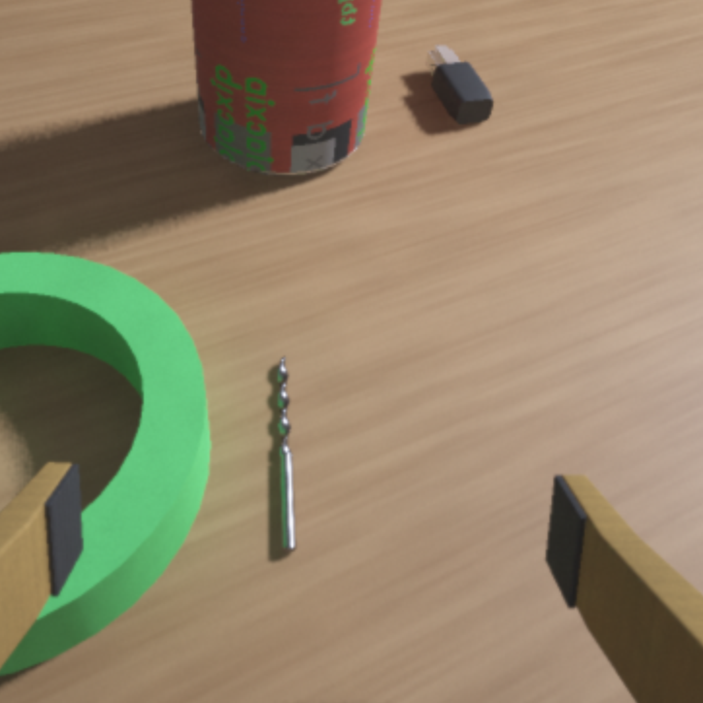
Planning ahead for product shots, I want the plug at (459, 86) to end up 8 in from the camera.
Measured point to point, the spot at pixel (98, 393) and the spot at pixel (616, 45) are 12 in apart.
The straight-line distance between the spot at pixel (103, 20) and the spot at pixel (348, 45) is 6 in.
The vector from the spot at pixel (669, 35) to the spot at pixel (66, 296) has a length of 13 in.
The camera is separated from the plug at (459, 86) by 12 in.
